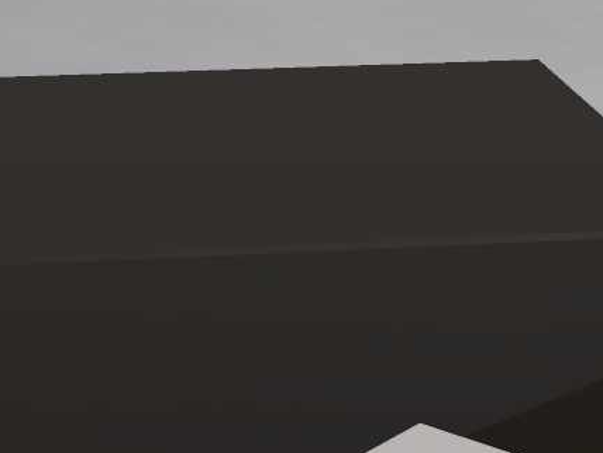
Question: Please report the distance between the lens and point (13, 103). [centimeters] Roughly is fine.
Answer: 37 cm

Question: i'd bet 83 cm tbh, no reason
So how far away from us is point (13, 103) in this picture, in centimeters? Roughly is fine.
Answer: 37 cm

